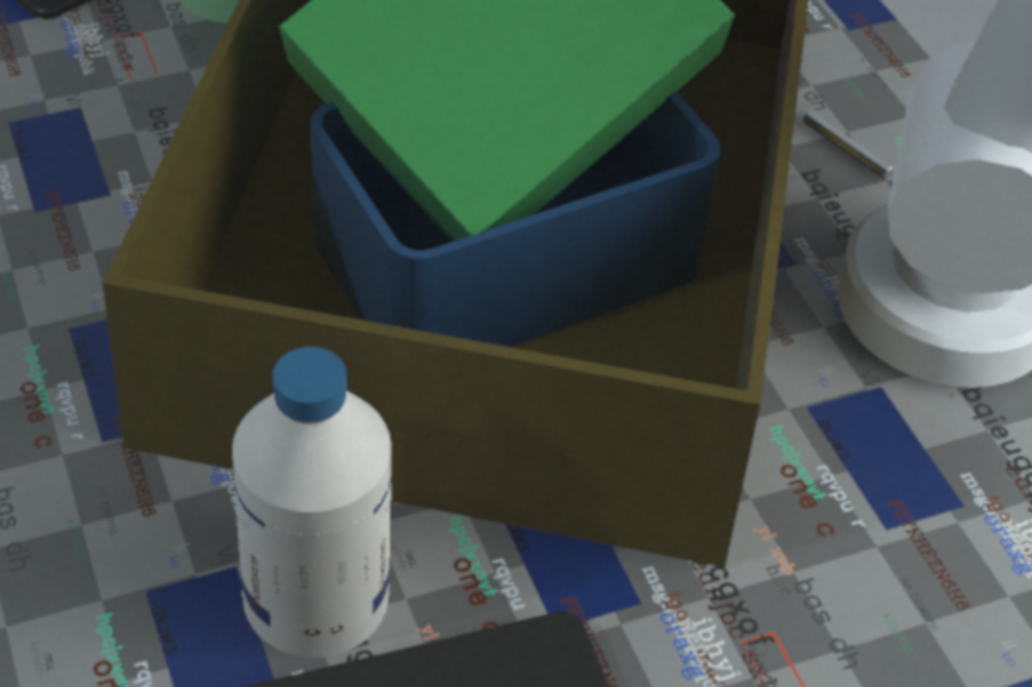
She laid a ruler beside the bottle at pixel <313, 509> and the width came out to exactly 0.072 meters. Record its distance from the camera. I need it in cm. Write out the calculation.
True size ~ 7.2 cm (given)
Edges: (237, 502), (388, 502)
Size in pixels = 388 - 237 = 151 px
Focal length ~ 1890 px
Distance = focal length * true size / size in pixels = 1890 * 7.2 / 151 = 90.1 cm
